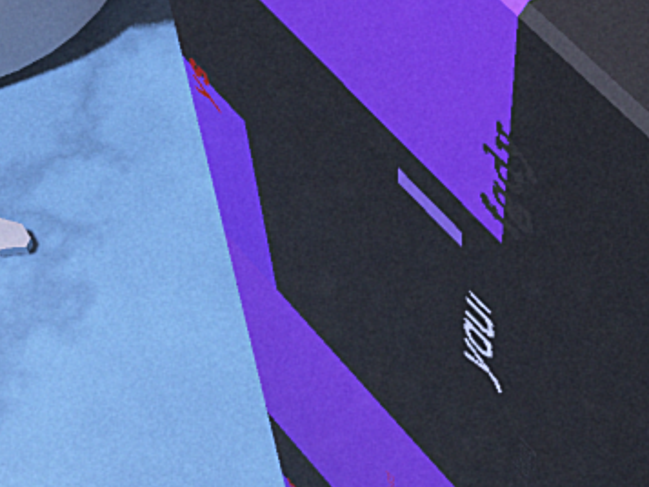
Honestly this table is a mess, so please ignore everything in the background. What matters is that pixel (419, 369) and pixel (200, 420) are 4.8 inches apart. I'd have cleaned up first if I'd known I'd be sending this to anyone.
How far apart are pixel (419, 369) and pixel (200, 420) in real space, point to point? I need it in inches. 4.8
